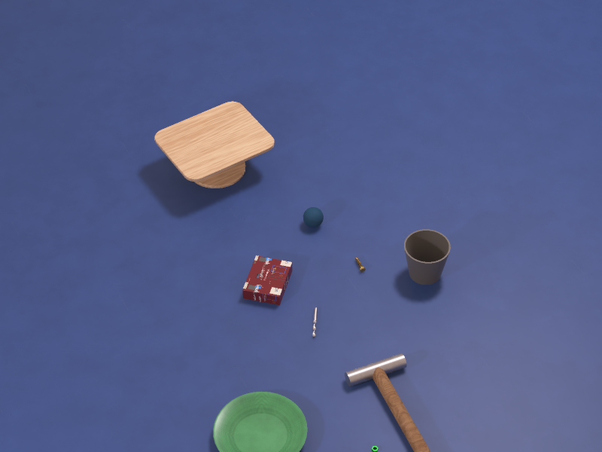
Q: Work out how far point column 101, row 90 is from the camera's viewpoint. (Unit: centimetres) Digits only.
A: 285
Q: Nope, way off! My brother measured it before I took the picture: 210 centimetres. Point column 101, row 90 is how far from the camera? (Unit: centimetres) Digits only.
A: 210
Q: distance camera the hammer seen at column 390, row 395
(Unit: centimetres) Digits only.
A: 164
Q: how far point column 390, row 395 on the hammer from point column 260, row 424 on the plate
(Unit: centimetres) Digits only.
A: 17
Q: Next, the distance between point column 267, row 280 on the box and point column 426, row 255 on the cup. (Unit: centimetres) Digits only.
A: 23
